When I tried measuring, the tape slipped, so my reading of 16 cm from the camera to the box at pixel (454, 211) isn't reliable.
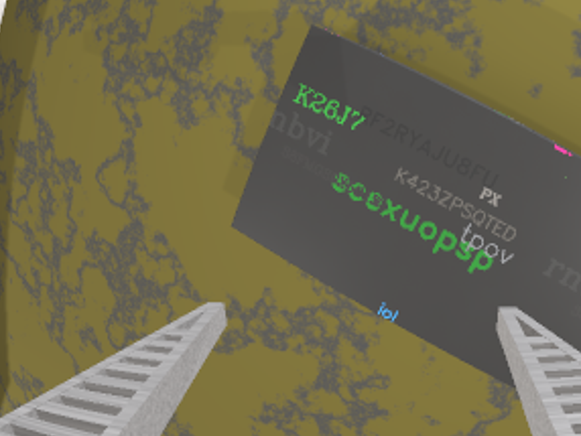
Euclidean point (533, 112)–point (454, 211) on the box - 9 cm.
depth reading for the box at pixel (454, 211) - 25 cm.
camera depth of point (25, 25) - 45 cm.
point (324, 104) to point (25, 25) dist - 39 cm.
